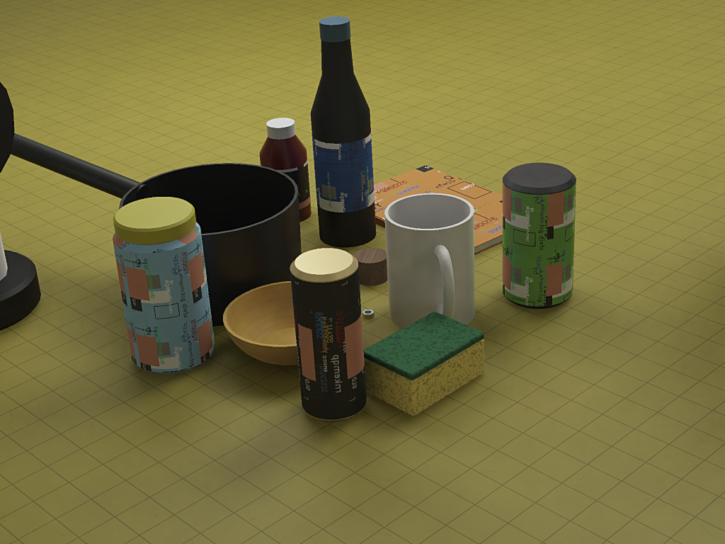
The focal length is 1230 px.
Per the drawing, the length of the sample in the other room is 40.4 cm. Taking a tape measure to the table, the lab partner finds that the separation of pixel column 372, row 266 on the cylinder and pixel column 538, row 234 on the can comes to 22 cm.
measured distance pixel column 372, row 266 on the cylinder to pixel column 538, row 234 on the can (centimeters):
22
